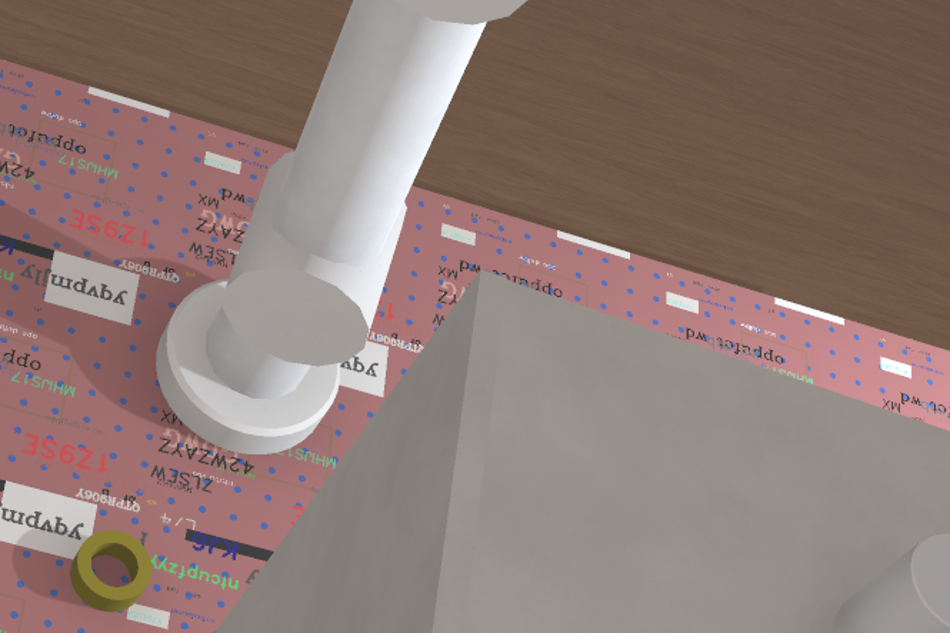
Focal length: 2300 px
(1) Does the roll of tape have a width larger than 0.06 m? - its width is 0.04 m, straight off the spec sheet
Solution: no
